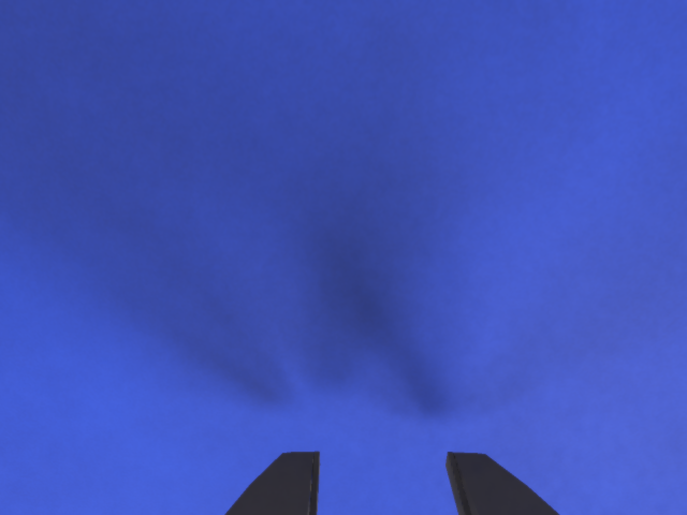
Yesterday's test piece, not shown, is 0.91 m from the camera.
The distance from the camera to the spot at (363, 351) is 0.095 m.
